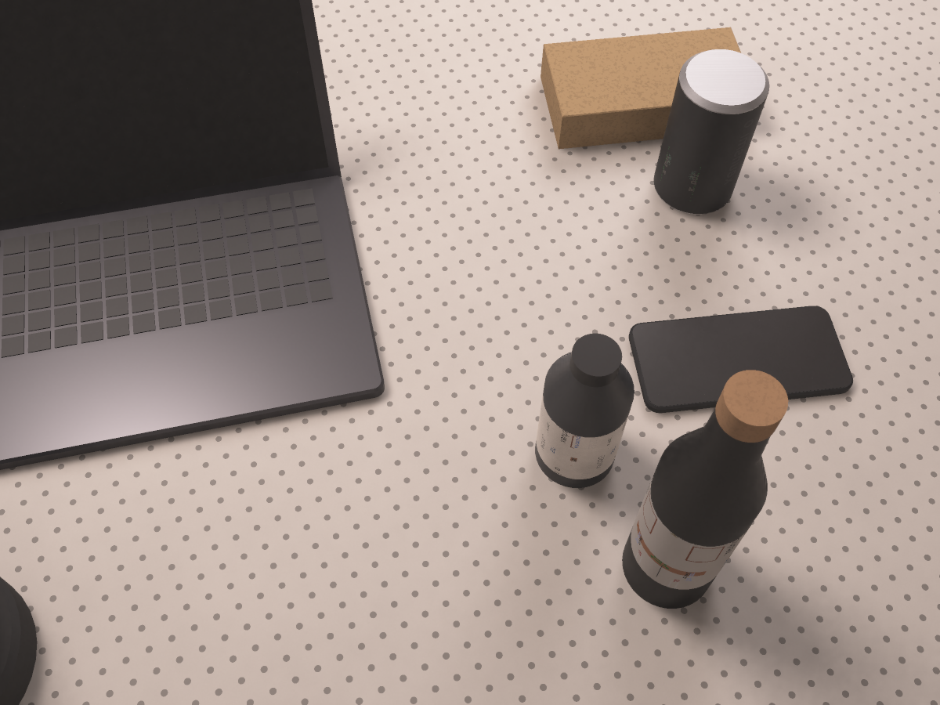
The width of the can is 6cm.
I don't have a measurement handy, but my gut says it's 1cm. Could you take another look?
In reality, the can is 6cm wide.
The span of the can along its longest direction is 13cm.
